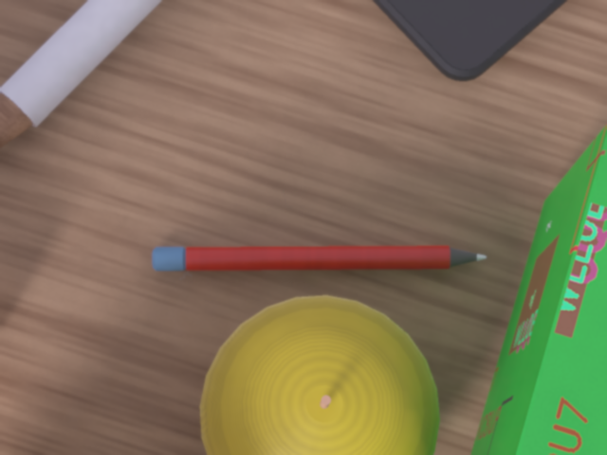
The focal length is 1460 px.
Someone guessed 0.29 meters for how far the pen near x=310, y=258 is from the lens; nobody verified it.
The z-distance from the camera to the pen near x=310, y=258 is 0.47 meters.
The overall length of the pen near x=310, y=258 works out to 0.11 meters.
